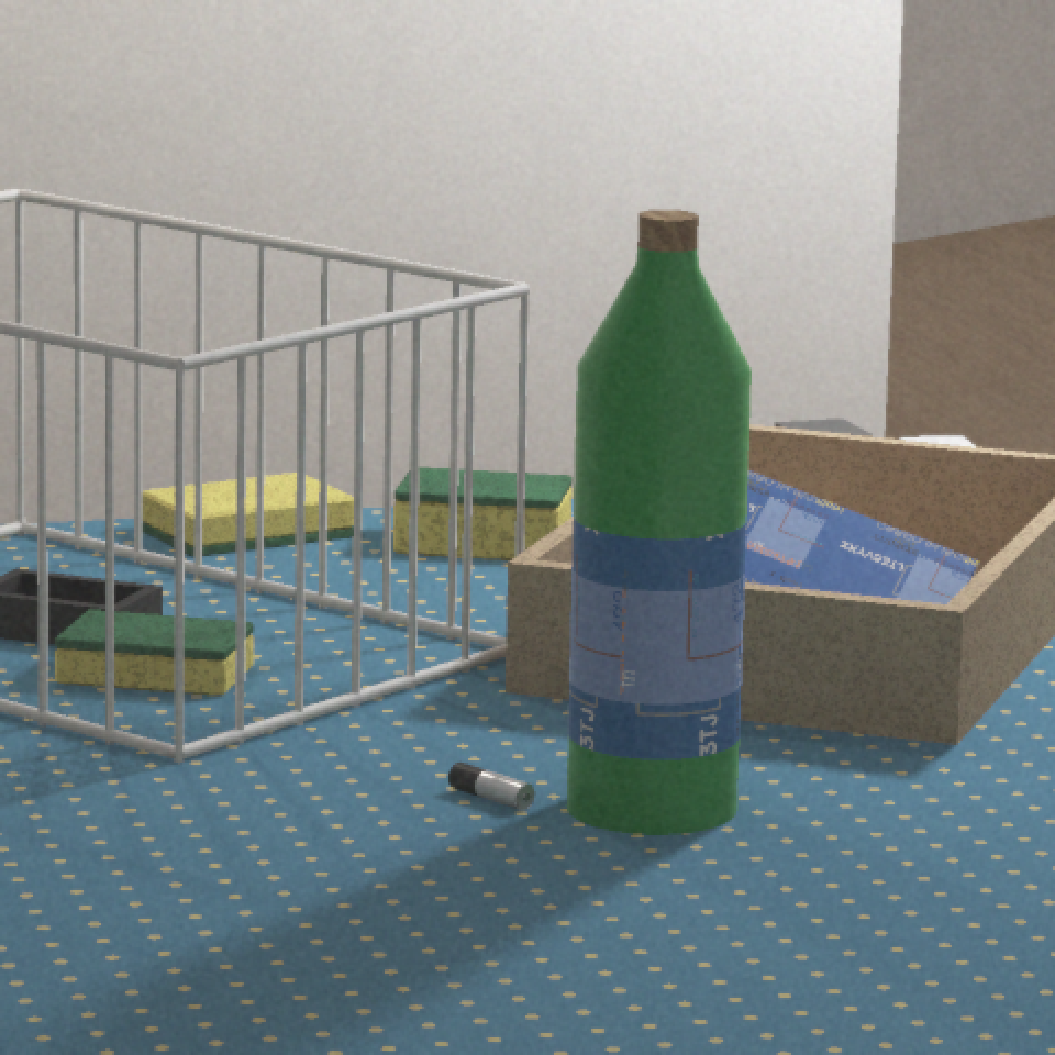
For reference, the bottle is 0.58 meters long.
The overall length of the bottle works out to 0.58 meters.
